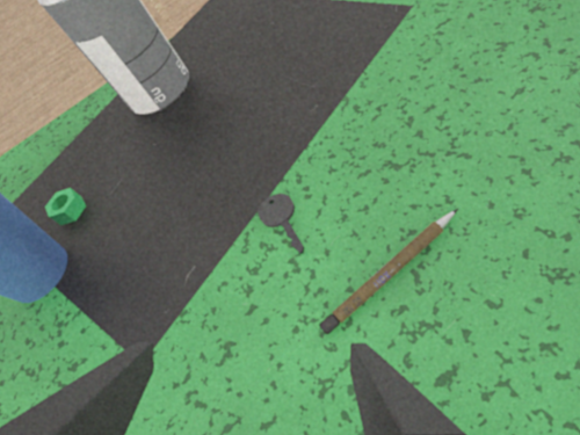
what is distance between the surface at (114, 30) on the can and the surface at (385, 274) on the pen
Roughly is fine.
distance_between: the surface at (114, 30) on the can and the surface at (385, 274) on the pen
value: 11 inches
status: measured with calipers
11 inches
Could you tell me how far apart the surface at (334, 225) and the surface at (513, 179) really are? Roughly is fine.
4 inches
